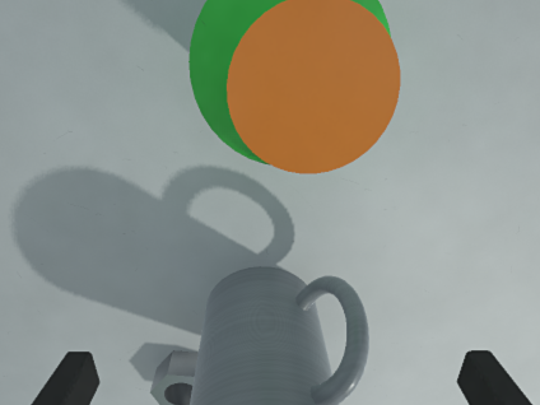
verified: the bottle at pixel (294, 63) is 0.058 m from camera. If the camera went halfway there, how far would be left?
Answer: 0.029 m
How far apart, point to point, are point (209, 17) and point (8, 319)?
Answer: 0.258 m
